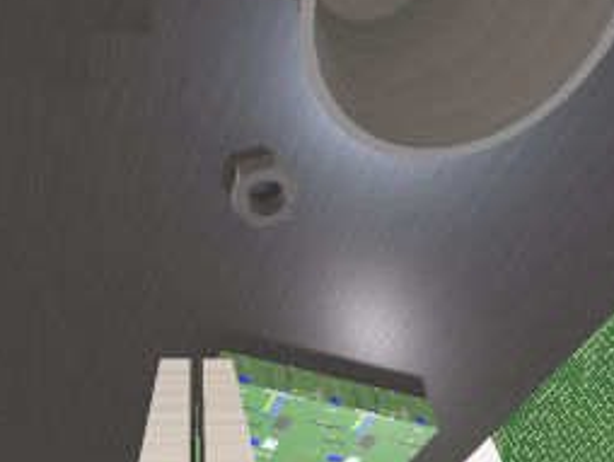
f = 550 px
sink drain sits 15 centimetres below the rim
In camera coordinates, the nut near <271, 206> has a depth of 25 centimetres.
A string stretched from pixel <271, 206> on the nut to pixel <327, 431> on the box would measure 14 centimetres.
